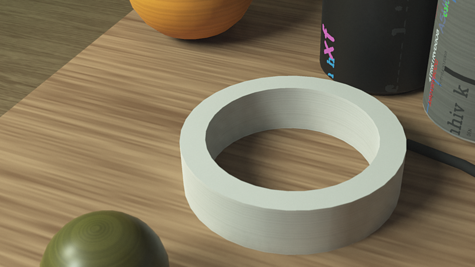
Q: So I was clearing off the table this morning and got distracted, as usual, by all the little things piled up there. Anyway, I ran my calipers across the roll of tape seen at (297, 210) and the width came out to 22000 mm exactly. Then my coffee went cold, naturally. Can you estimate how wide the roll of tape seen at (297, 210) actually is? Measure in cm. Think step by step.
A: 22000 mm can't be right, so I'll go by the picture.
Depth ≈ 28.5 cm
Edge pixels: (182, 165), (403, 165)
Span in the image = 403 - 182 = 221 px
Focal length ≈ 680 px
Physical span = depth × span in the image / focal length = 28.5 × 221 / 680 = 9.3 cm
